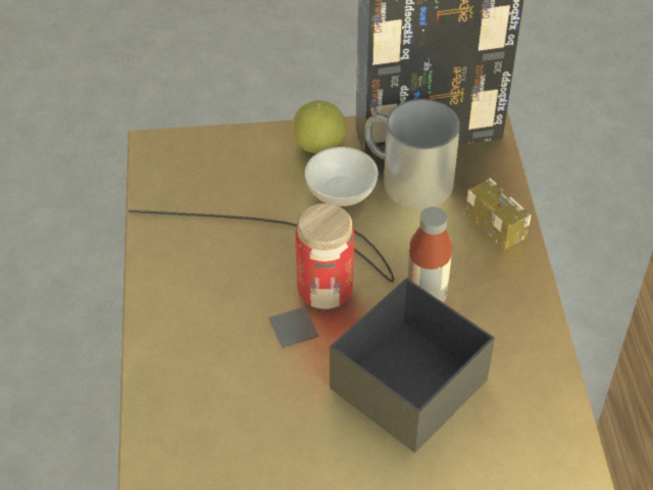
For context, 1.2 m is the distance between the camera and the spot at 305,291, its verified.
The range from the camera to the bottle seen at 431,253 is 1.1 m.
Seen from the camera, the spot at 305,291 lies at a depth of 1.2 m.
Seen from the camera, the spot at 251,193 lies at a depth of 1.3 m.
